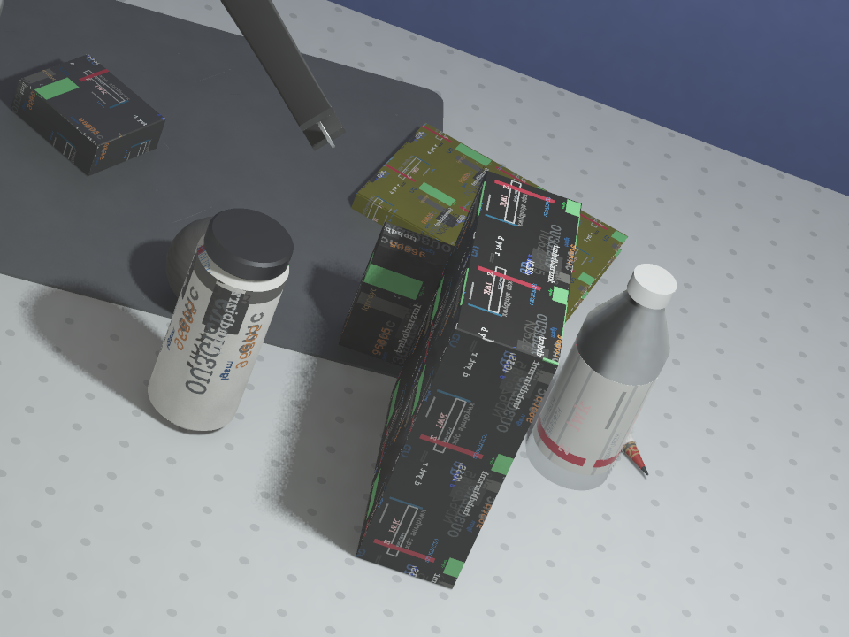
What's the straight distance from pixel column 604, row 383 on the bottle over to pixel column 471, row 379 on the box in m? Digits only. 0.18
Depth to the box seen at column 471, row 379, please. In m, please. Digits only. 1.67
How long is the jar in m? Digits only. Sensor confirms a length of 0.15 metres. 0.15
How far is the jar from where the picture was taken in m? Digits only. 1.71
